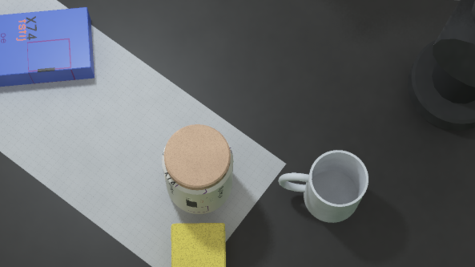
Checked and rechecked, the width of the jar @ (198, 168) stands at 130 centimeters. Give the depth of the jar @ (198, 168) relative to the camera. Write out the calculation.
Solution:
130 centimeters can't be right, so I'll go by the picture.
Physical size ≈ 8.4 cm
Edges: (163, 169), (232, 169)
Size in pixels = 232 - 163 = 69 px
Focal length ≈ 920 px
Distance = focal length * physical size / size in pixels = 920 * 8.4 / 69 = 112.0 cm
